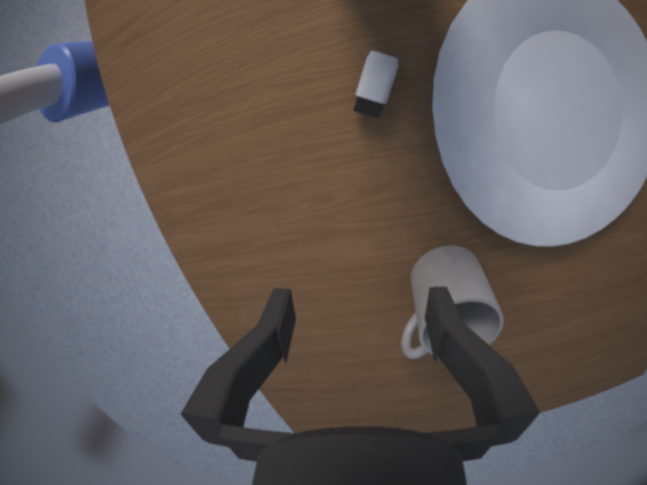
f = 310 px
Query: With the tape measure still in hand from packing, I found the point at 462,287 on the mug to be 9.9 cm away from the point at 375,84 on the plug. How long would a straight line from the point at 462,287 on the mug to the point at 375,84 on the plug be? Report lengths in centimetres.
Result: 9.9 cm
